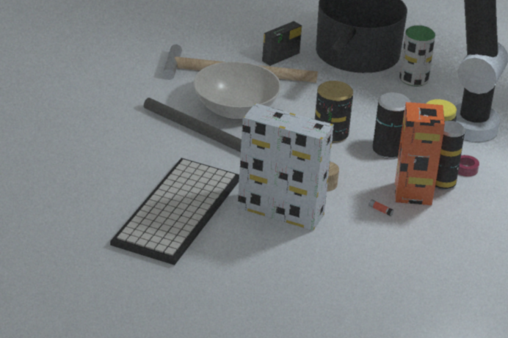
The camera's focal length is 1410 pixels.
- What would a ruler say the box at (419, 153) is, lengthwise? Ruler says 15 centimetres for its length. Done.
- 15 centimetres
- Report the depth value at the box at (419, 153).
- 200 centimetres
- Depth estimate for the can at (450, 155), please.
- 205 centimetres
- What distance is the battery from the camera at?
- 203 centimetres
